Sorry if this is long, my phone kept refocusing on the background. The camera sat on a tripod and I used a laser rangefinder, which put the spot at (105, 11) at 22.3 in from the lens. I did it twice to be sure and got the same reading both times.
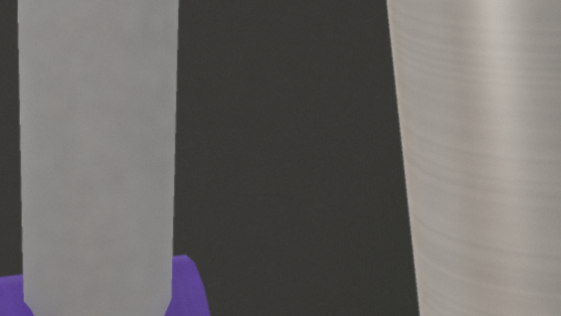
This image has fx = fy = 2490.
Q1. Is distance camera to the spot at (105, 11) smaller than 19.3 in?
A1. No.

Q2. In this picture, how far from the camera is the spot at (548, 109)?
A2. 8.1 in.

